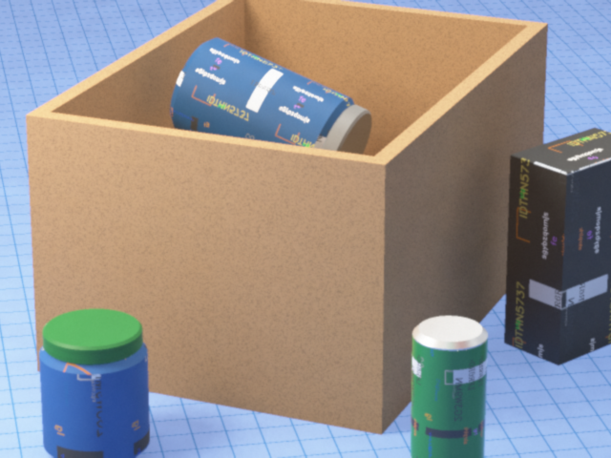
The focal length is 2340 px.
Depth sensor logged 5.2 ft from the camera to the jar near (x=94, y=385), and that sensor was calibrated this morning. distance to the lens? It's 5.2 ft away.
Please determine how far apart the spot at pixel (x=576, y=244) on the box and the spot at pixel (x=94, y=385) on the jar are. 1.3 ft
